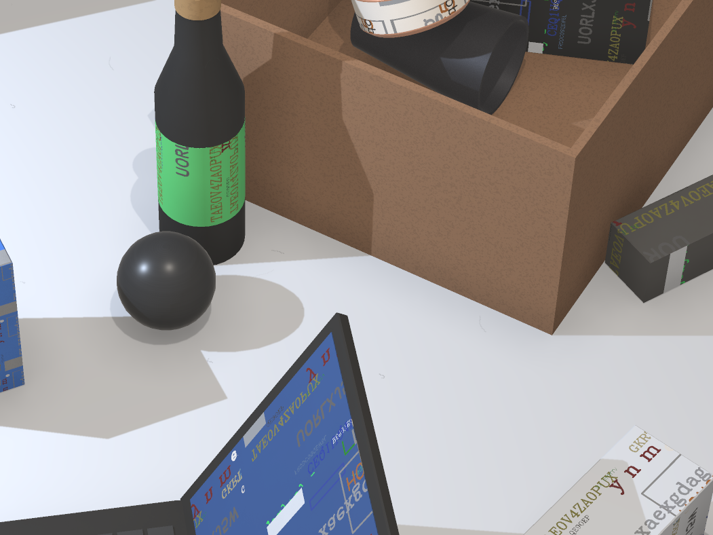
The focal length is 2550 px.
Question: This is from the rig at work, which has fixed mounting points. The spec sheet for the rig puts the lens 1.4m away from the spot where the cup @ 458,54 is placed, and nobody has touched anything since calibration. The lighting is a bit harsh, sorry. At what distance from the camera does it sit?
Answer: 1.4m

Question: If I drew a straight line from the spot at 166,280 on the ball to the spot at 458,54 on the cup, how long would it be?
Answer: 0.23m

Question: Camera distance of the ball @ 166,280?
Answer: 1.29m

